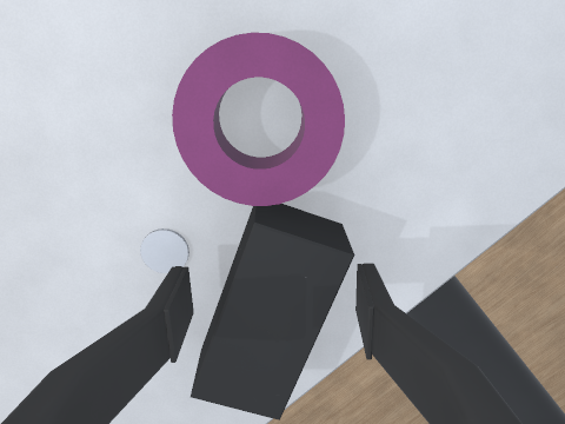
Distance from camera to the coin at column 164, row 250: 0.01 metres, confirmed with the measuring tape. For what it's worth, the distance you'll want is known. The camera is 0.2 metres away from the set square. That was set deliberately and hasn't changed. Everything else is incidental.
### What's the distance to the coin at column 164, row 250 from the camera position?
It looks closer to 0.195 metres, so I'd double-check that 0.01 metres.

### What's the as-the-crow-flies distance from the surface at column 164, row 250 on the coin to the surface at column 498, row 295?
1.005 metres

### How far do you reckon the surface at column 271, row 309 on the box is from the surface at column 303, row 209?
0.045 metres

